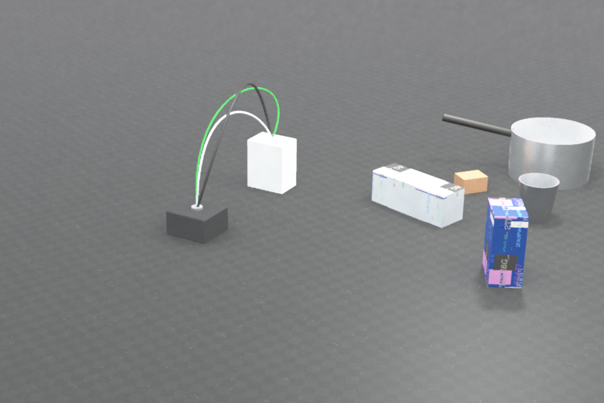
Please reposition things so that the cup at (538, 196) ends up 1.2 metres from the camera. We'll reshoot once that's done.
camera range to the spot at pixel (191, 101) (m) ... 3.2
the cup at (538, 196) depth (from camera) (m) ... 2.4
